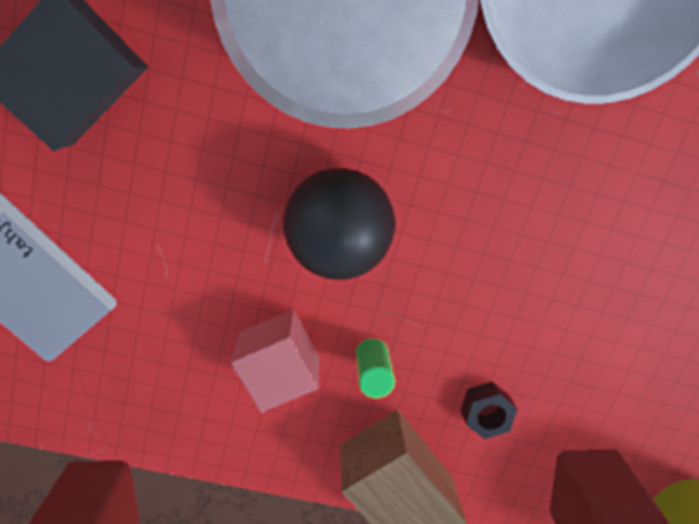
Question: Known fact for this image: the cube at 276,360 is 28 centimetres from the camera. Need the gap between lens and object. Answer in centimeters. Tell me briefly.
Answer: According to the information above, 28 centimetres.

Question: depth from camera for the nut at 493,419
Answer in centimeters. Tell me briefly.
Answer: The depth is 33.2 centimetres.

